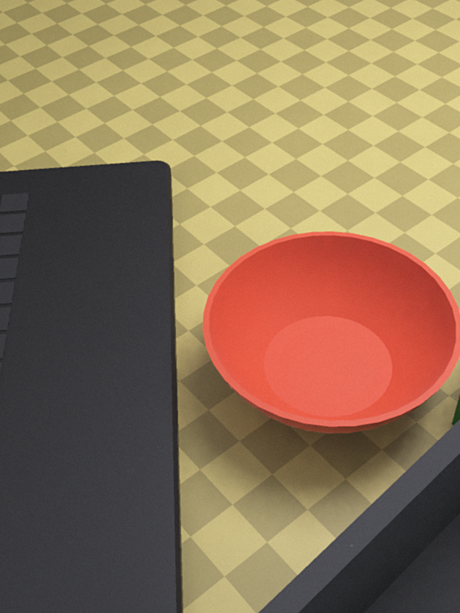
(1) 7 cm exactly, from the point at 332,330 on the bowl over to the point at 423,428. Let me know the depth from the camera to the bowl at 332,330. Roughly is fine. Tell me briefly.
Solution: 42 cm from the camera.
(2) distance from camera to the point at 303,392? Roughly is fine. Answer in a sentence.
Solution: The camera is 39 cm from the point at 303,392.
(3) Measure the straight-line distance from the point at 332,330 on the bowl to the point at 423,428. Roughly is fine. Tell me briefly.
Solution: According to the information above, 7 cm.
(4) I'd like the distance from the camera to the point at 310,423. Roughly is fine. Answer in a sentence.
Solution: It's 34 cm away.
